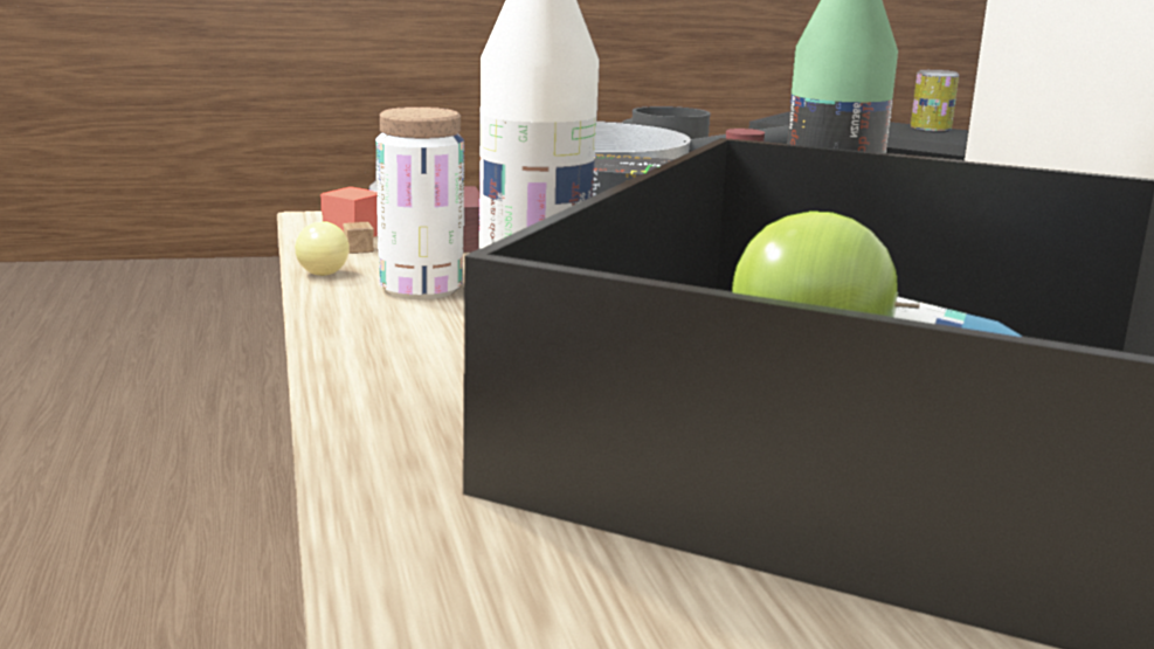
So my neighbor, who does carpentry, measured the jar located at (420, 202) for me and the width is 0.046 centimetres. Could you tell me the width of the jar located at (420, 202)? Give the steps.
0.046 centimetres can't be right, so I'll go by the picture.
Distance from the camera ≈ 81.7 cm
Edges: (378, 203), (462, 203)
Span in pixels = 462 - 378 = 84 px
Focal length ≈ 1110 px
Physical span = distance from the camera * span in pixels / focal length = 81.7 * 84 / 1110 = 6.2 cm
